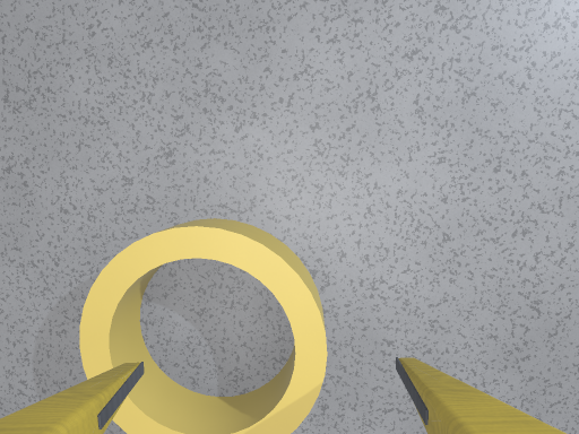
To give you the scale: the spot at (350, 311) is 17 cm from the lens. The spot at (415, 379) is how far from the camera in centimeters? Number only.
10.8

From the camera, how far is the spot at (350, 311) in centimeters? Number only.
17

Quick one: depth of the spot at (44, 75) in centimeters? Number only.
16.3

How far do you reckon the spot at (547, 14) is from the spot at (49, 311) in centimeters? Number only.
29.9

